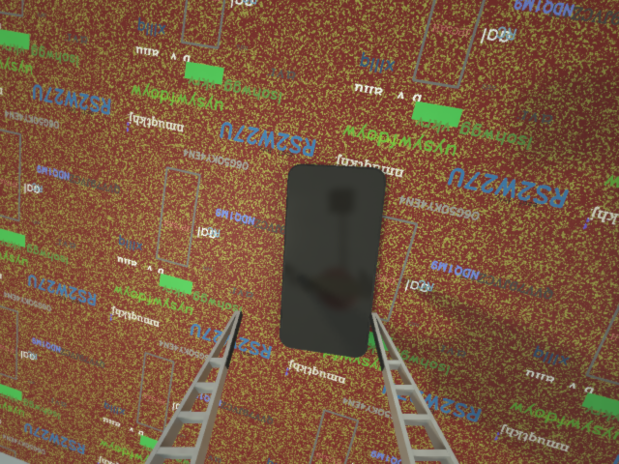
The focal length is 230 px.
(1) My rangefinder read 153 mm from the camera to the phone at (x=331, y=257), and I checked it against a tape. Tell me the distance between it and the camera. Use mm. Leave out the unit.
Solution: 153
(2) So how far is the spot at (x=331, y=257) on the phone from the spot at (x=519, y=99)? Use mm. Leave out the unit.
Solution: 146
